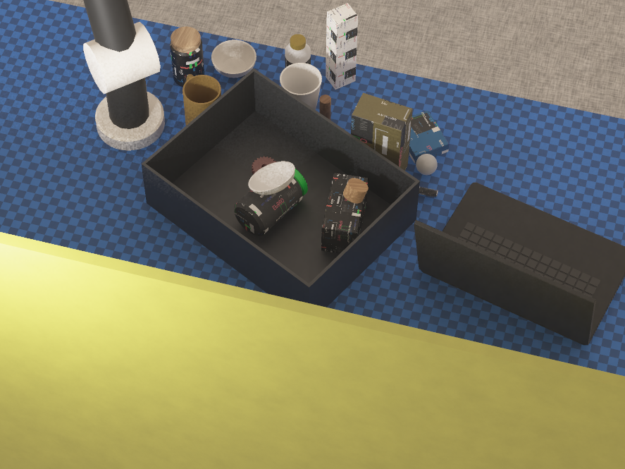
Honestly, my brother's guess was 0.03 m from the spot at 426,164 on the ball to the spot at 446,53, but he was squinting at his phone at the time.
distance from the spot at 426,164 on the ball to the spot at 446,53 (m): 1.42
